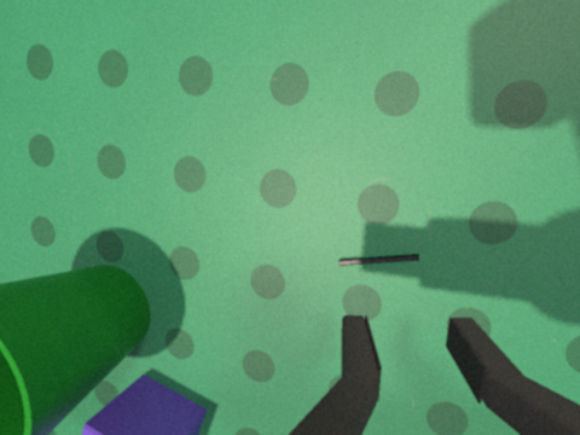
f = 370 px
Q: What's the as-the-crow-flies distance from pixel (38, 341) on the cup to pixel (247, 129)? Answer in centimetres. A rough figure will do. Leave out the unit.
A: 12
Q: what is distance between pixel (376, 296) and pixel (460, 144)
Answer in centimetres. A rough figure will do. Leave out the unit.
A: 8
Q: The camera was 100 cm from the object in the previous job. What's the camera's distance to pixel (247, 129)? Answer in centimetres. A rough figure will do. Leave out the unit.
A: 18
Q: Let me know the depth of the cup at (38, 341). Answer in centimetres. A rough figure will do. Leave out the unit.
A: 14
